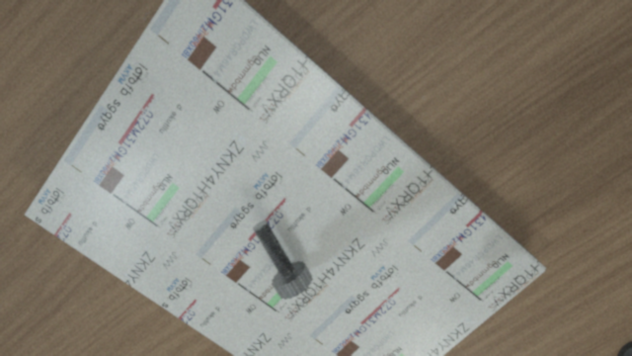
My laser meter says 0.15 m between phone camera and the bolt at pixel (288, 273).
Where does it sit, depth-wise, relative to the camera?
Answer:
0.15 m
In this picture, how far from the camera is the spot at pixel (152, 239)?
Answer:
0.158 m
